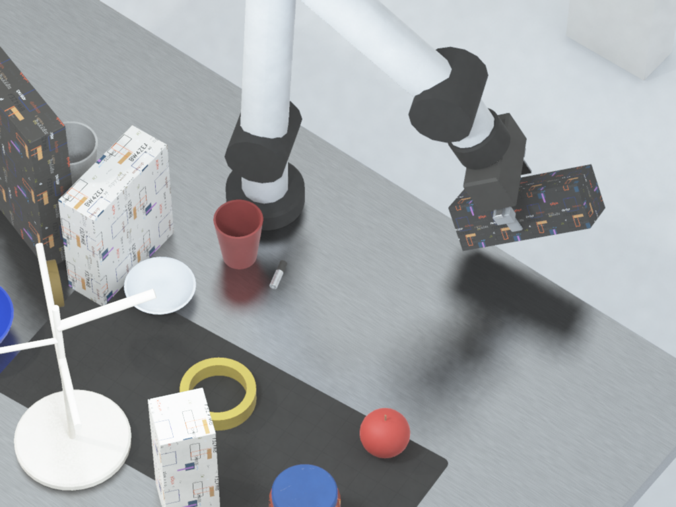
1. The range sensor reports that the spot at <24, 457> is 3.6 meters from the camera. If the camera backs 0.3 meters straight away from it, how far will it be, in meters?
3.9 meters
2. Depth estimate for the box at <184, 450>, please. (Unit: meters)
3.42 meters
